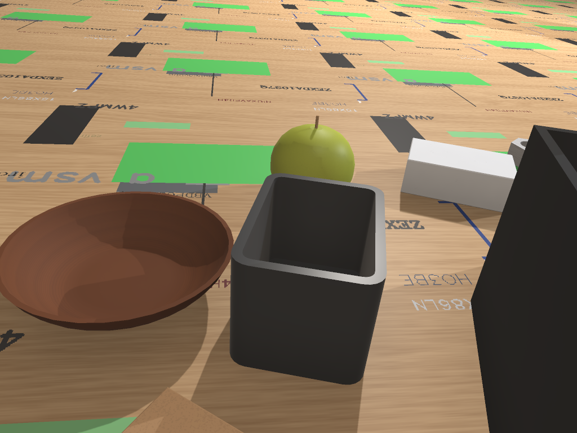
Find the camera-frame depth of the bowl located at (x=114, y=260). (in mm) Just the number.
305

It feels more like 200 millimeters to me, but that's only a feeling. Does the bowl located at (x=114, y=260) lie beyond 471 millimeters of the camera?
No.

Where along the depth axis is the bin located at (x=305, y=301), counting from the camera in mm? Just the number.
214

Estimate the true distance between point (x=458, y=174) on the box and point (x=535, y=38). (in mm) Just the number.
1201

